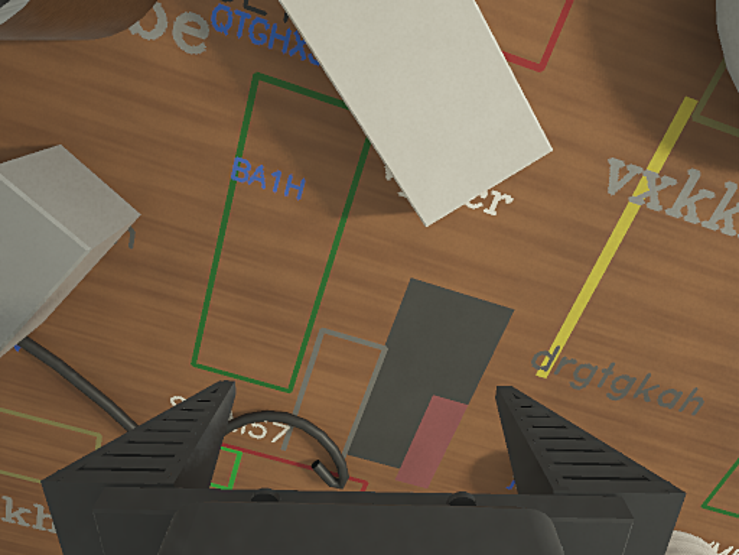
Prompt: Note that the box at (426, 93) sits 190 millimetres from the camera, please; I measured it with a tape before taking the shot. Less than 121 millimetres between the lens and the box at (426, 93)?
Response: No

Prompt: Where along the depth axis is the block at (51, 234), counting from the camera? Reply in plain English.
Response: 191 millimetres from the camera.

